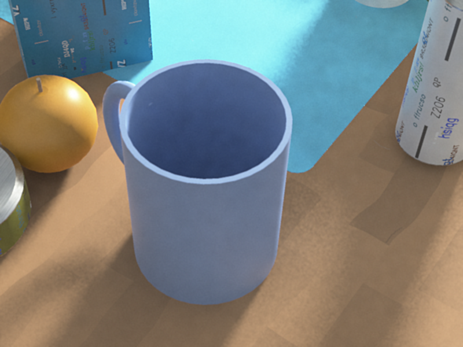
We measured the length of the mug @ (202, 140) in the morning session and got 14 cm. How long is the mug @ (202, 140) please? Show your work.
True size = 14.0 cm, as given
There's nothing to calculate: the length is 14.0 cm.
